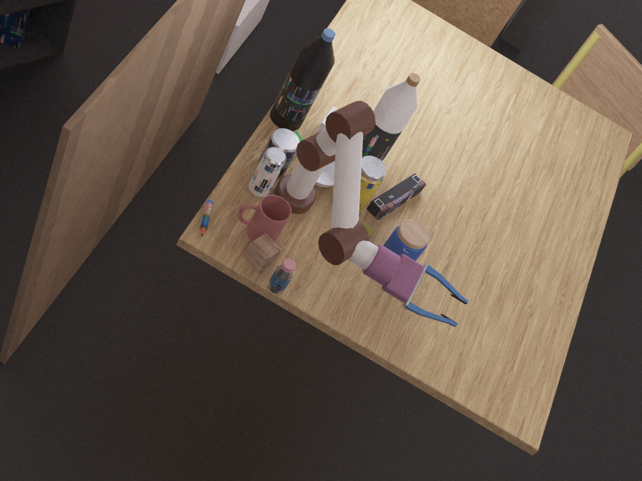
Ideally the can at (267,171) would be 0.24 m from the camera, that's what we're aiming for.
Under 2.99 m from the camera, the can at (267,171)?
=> Yes
